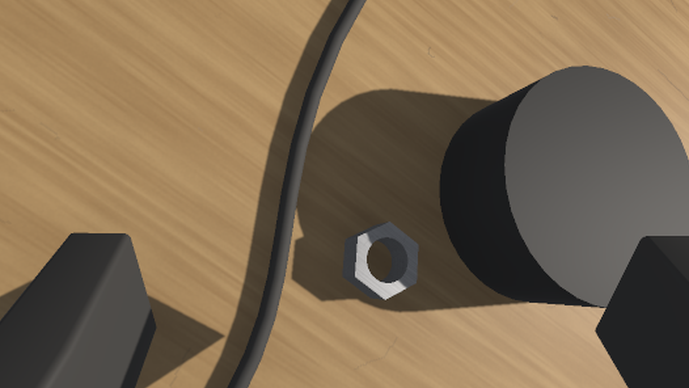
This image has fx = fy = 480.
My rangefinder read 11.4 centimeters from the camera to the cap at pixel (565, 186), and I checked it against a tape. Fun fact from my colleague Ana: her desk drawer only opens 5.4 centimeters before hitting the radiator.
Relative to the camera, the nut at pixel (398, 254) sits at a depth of 12.1 centimeters.
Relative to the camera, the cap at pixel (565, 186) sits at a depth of 11.4 centimeters.
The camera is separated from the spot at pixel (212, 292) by 10.7 centimeters.
